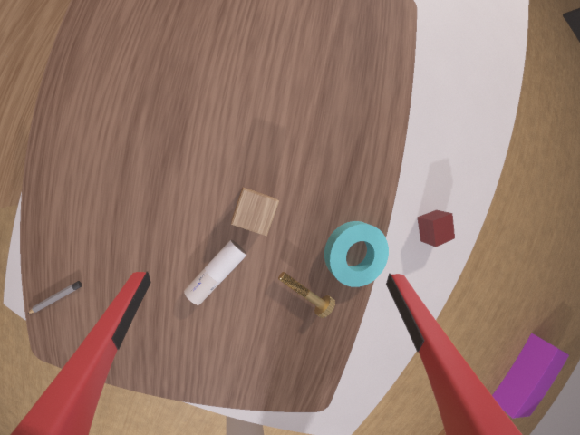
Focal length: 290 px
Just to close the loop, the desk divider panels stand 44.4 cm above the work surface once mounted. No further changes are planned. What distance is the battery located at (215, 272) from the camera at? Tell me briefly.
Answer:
Depth: 25.6 cm.
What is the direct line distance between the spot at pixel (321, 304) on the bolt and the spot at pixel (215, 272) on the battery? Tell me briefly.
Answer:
roughly 11.1 cm
